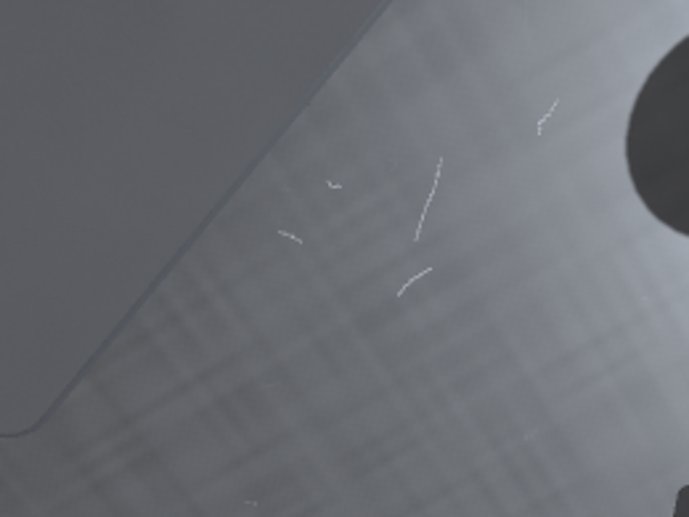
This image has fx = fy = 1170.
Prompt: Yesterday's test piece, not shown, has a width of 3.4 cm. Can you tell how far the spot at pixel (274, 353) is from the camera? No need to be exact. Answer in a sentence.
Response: The camera sees the spot at pixel (274, 353) at a depth of 25 cm.

